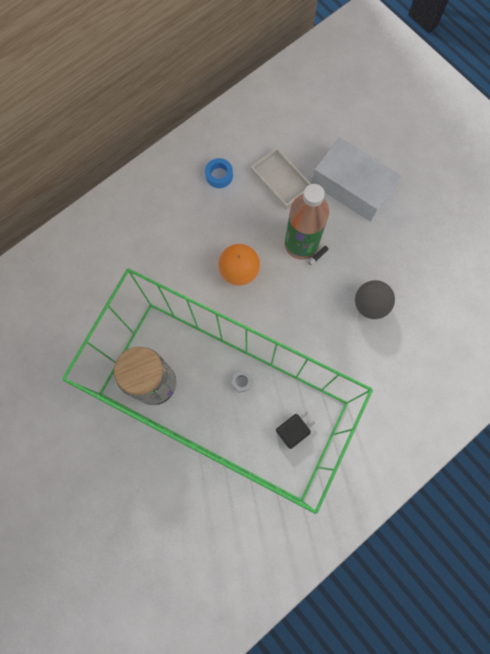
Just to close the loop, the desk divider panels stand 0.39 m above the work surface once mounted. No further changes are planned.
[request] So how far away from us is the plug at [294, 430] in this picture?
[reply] Around 0.856 m
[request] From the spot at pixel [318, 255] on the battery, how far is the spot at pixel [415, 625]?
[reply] Around 1.143 m
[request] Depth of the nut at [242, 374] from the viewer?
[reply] Around 0.887 m
